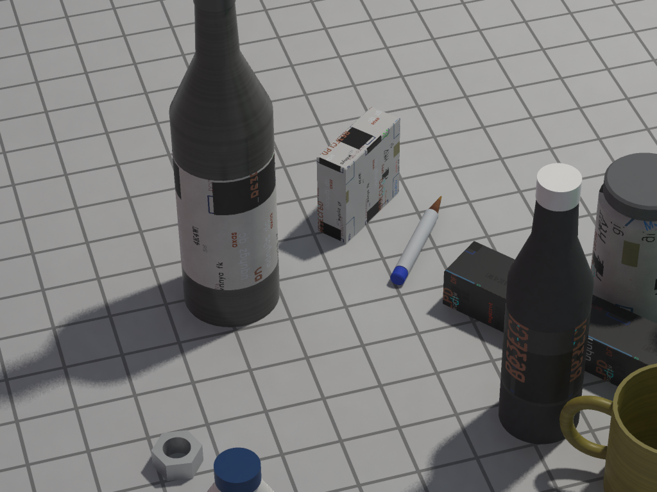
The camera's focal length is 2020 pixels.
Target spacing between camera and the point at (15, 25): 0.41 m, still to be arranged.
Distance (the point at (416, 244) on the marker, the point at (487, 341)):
0.11 m
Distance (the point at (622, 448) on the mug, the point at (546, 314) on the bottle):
0.11 m
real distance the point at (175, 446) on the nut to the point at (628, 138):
0.52 m
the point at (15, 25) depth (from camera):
1.87 m
